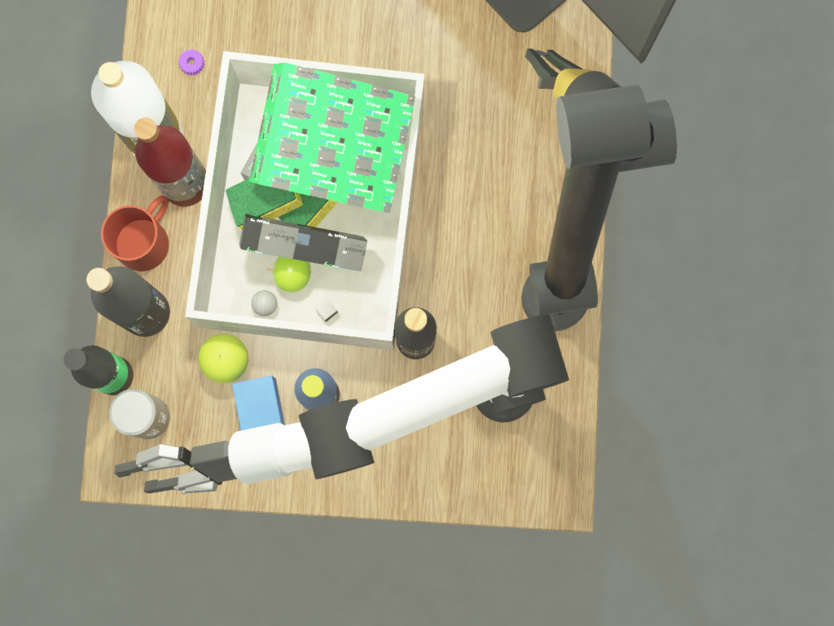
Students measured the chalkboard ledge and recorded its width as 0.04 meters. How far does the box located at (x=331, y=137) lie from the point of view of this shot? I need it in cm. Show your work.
True size ≈ 20.7 cm
Opposite edges: (262, 121), (402, 152)
Size in pixels = √((402 - 262)² + (152 - 121)²) = 143 px
Focal length ≈ 1310 px
Distance = focal length × true size / size in pixels = 1310 × 20.7 / 143 = 189.6 cm
